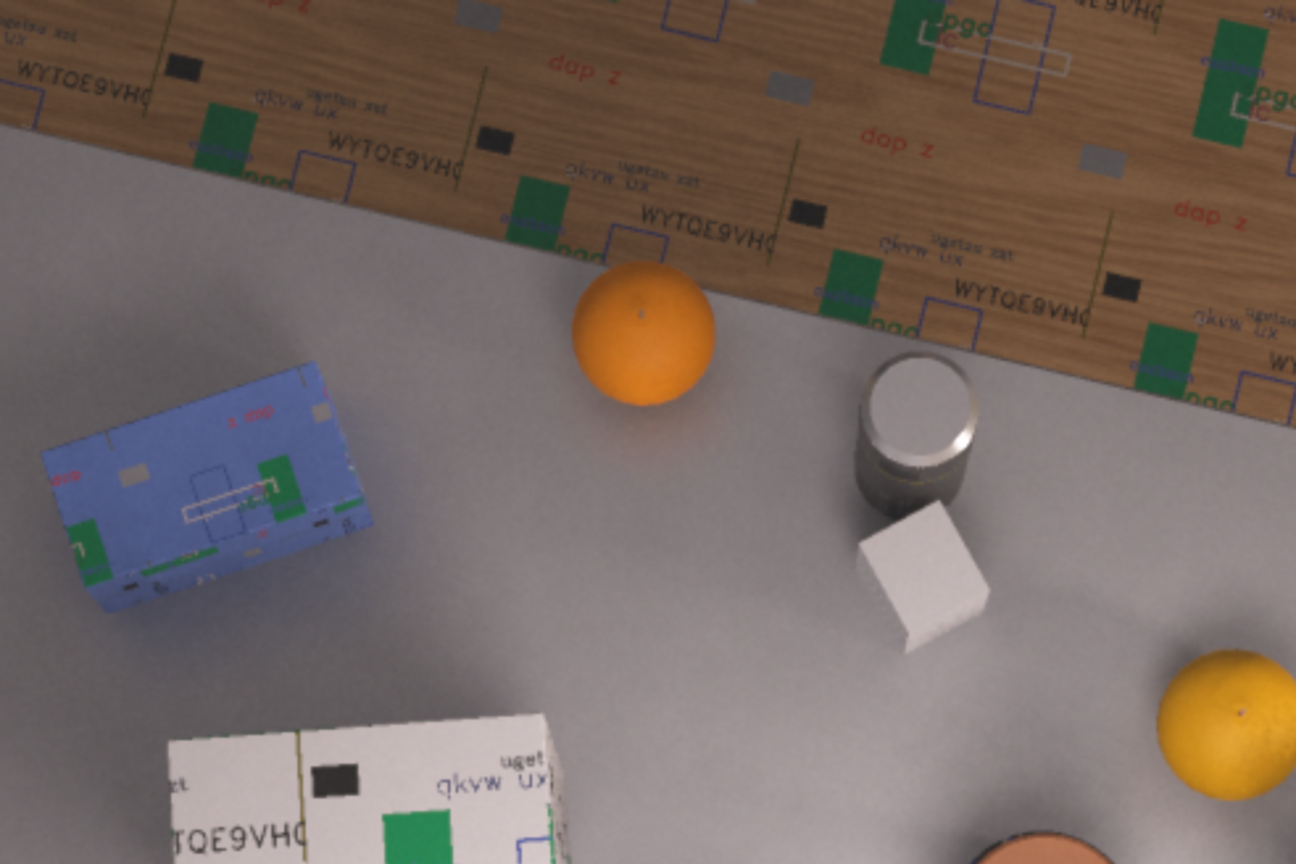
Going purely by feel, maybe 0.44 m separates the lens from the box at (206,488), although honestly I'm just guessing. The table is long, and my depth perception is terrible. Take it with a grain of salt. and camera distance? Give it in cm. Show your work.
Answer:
Actual size ≈ 13.5 cm
Opposite edges: (69, 534), (346, 442)
Size in pixels = sqrt((346 - 69)^2 + (534 - 442)^2) = 292 px
Focal length ≈ 4150 px
Depth = focal length * actual size / size in pixels = 4150 * 13.5 / 292 = 191.9 cm
